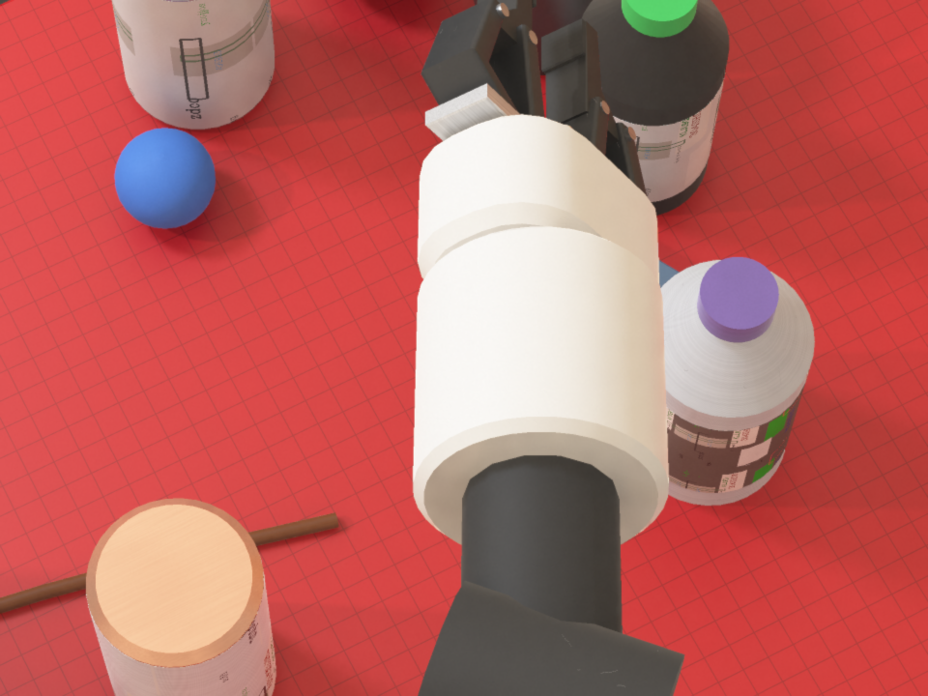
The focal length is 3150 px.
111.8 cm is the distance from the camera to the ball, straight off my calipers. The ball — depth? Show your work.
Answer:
Distance: about 111.8 cm (from the question)
No estimate is needed, so the answer is 111.8 cm.
